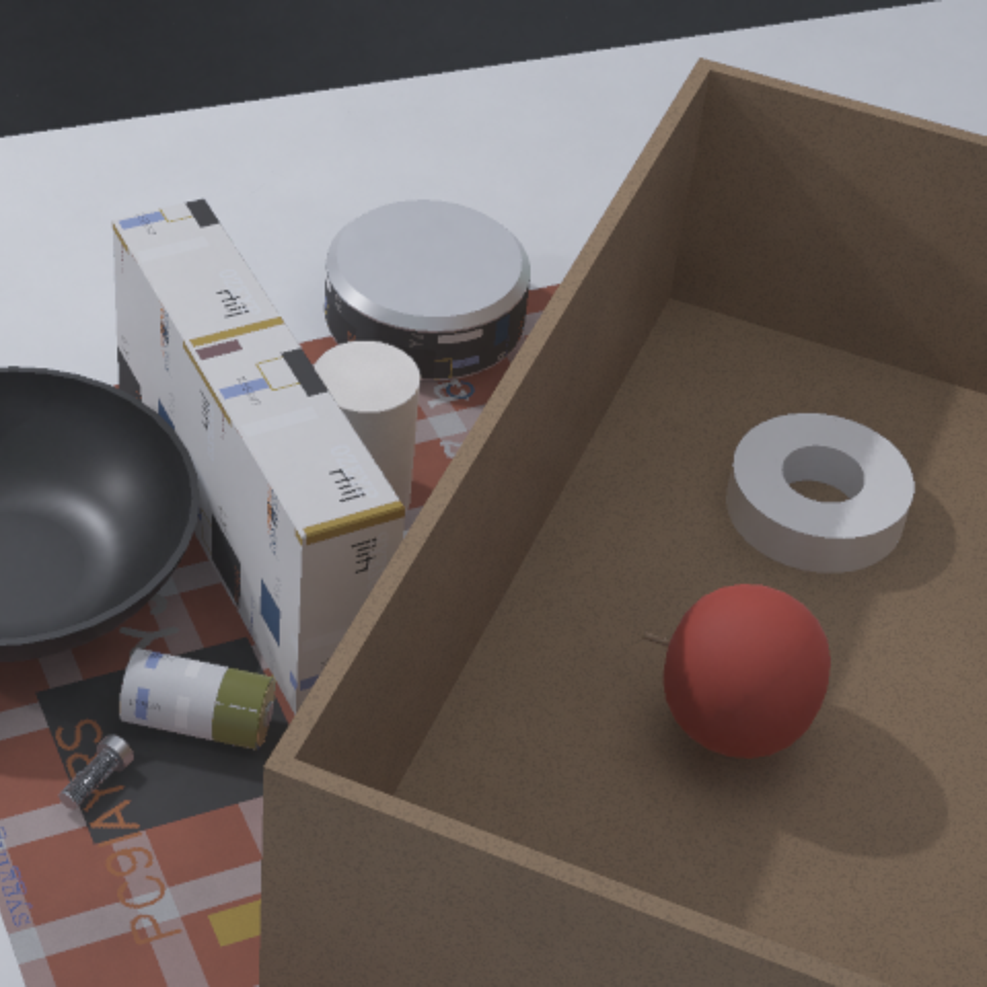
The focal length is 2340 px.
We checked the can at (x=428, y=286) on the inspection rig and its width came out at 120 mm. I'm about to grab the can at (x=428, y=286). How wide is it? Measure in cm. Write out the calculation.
Real size = 12.0 cm (your figure)
Answer: 12.0 cm
